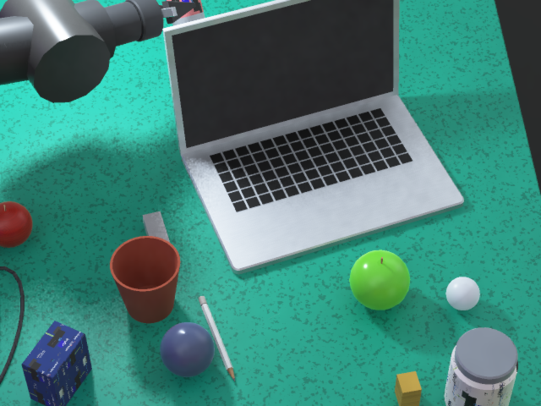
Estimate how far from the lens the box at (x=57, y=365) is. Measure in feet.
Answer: 4.9 ft
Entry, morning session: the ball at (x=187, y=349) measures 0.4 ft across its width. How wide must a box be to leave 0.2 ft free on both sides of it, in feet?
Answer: 0.8 ft
